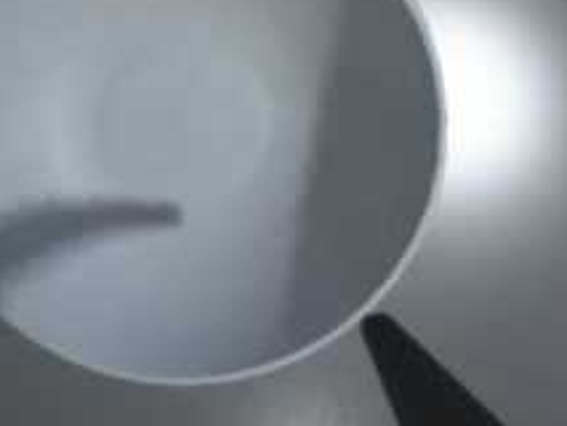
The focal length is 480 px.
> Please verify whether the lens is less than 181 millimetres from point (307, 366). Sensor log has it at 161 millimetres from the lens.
Yes
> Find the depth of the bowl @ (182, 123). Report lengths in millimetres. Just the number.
119
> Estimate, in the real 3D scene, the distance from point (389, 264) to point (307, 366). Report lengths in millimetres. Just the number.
68
